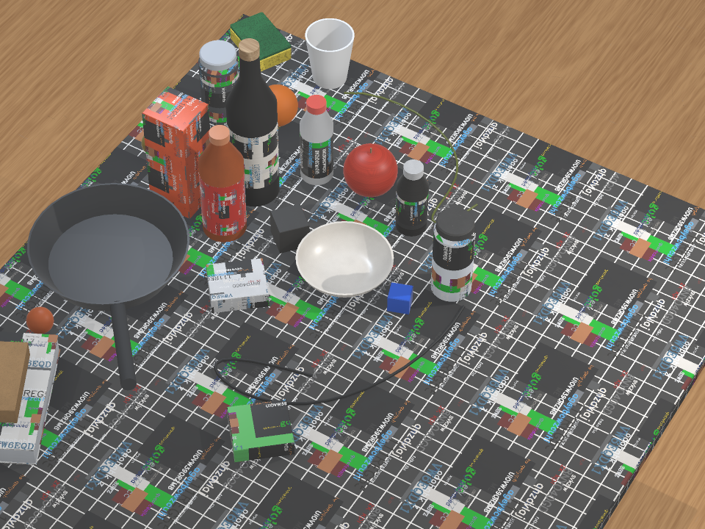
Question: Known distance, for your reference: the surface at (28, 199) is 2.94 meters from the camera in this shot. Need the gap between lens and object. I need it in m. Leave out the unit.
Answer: 2.94

